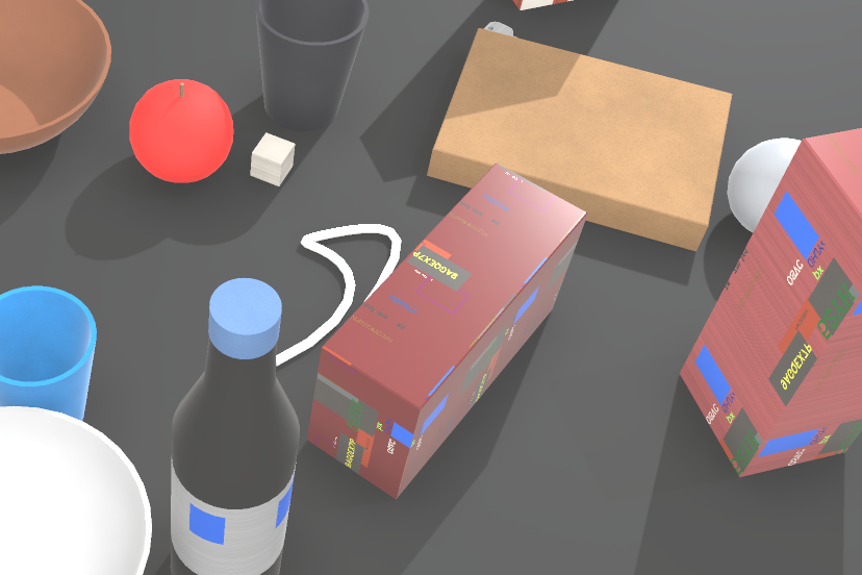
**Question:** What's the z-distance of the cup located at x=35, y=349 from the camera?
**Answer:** 784 mm

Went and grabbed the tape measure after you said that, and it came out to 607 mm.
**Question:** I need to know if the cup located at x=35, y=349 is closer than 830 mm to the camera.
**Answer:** Yes

